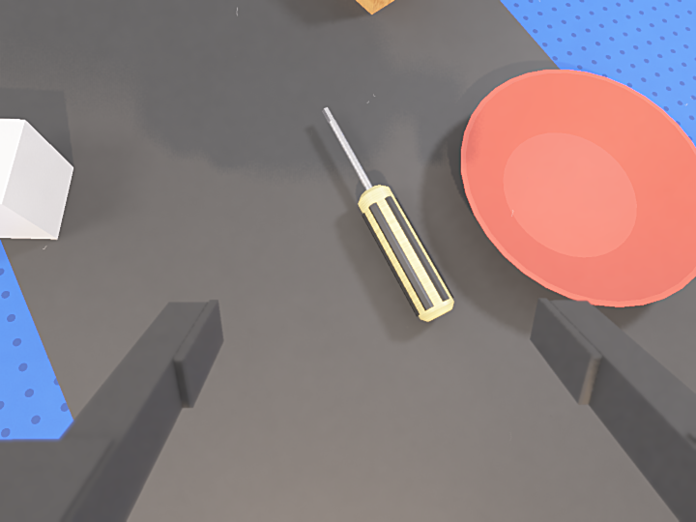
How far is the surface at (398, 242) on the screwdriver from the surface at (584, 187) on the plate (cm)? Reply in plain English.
They're about 13.5 centimeters apart.
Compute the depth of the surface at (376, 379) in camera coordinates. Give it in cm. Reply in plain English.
I'd say 21.8 centimeters.
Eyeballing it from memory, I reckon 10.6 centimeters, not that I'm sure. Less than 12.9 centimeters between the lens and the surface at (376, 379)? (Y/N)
N.
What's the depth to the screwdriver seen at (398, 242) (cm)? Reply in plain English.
22.1 centimeters.
